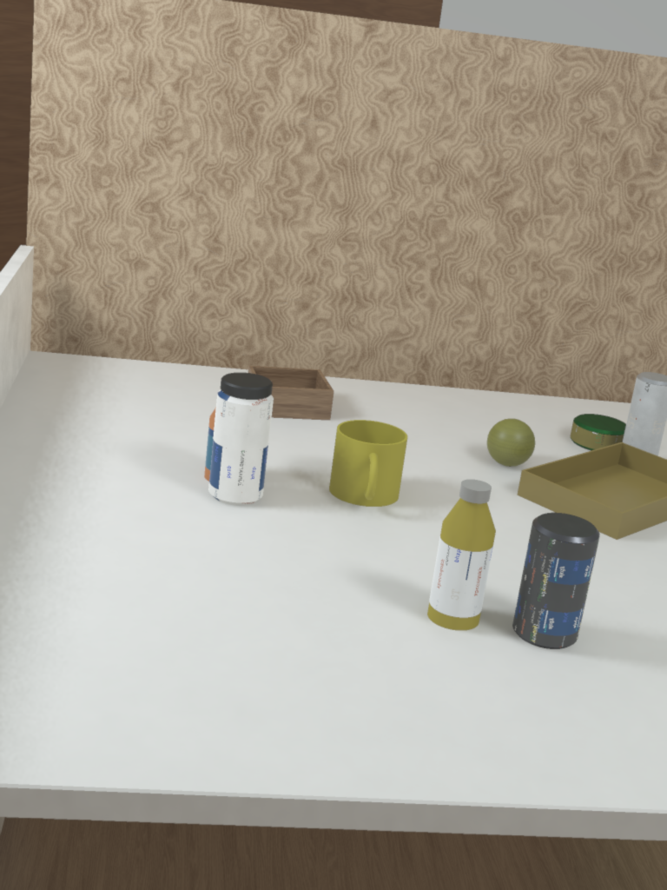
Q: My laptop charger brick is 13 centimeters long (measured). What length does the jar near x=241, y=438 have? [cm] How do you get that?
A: Distance from the camera: about 140.3 cm
Edge pixels: (233, 504), (247, 373)
Span in the image = sqrt((247 - 233)^2 + (504 - 373)^2) = 132 px
Focal length: about 1190 px
Physical span = distance from the camera * span in the image / focal length = 140.3 * 132 / 1190 = 15.6 cm
